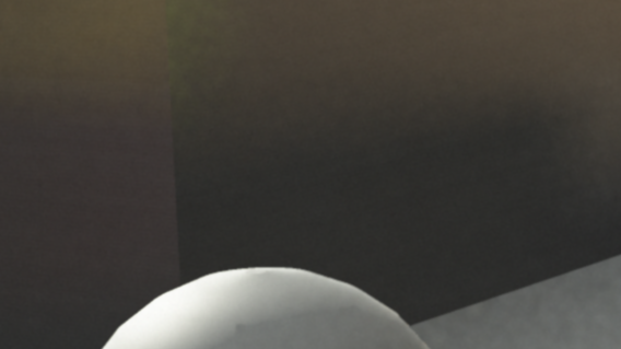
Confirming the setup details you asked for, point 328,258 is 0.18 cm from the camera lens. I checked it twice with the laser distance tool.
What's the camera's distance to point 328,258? I think there's been a mix-up: it looks like 40.9 cm, not 0.18 cm.
